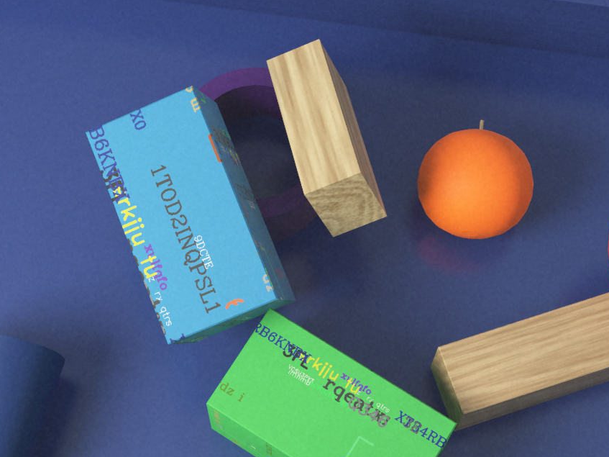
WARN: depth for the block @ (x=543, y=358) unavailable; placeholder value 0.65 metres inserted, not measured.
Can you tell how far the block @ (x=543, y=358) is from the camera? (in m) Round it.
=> roughly 0.89 metres
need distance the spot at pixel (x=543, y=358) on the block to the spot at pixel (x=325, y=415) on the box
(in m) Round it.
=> roughly 0.14 metres
